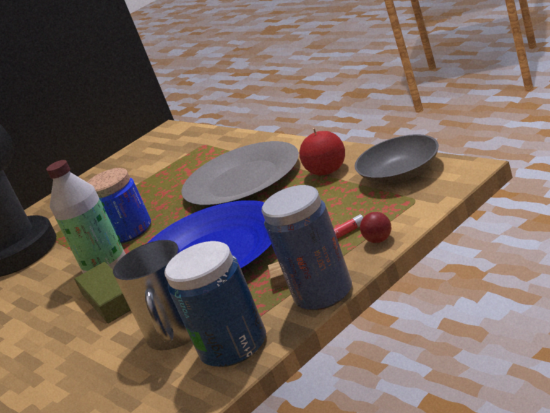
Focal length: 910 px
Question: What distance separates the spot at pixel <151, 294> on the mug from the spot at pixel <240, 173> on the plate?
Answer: Around 47.2 cm

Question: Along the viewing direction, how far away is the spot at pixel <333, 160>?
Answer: Around 135.1 cm

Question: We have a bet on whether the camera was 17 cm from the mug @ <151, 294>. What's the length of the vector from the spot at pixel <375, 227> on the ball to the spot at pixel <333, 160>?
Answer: Around 23.6 cm

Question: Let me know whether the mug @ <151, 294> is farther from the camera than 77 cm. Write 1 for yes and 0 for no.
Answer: 1

